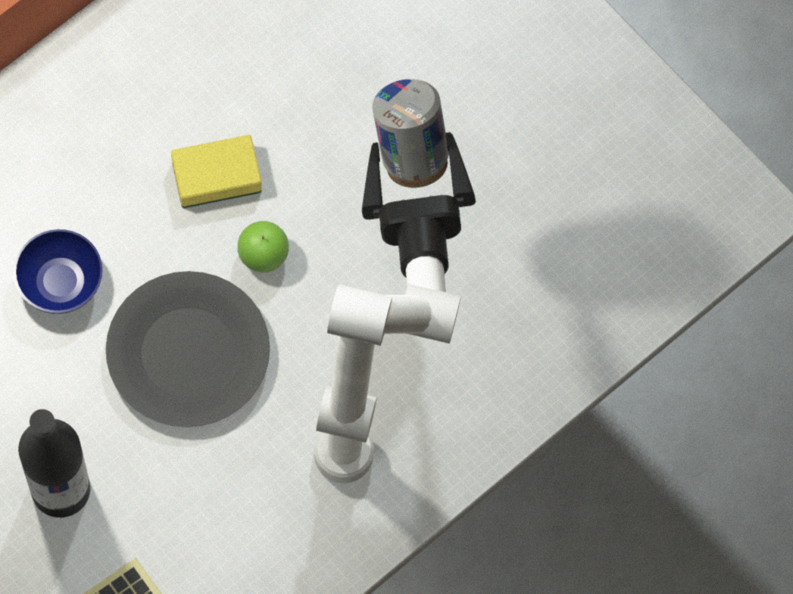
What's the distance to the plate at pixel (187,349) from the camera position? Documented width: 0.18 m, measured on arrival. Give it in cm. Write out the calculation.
Actual span = 18.0 cm, as given
Edge pixels: (131, 405), (244, 292)
Span in the image = √((244 - 131)² + (405 - 292)²) = 160 px
Focal length ≈ 2890 px
Depth = focal length · actual span / span in the image = 2890 · 18.0 / 160 = 325.1 cm
